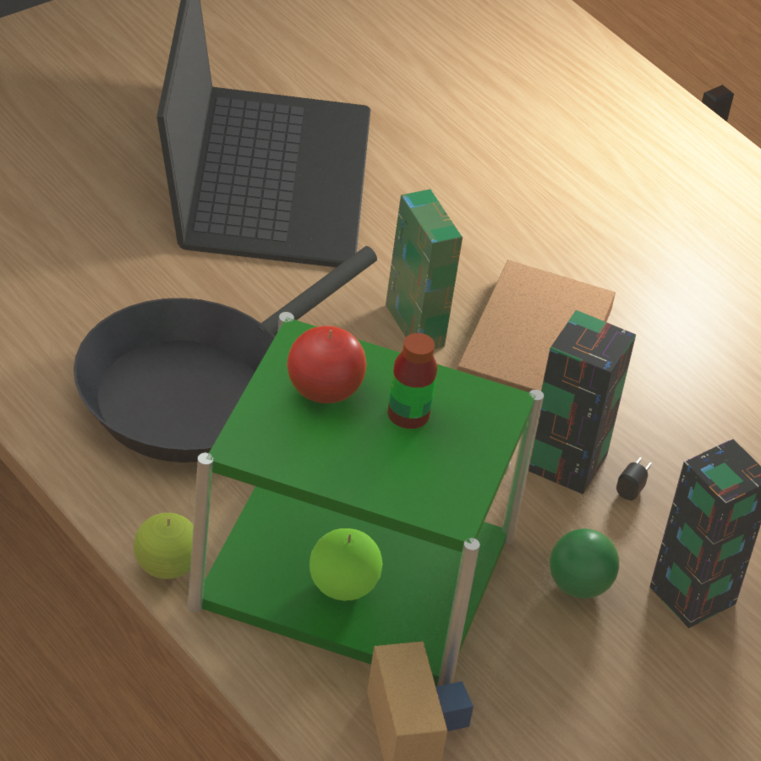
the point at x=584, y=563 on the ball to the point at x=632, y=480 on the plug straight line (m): 0.17
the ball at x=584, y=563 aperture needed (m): 0.07
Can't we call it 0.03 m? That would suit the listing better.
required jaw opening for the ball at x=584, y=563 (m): 0.07
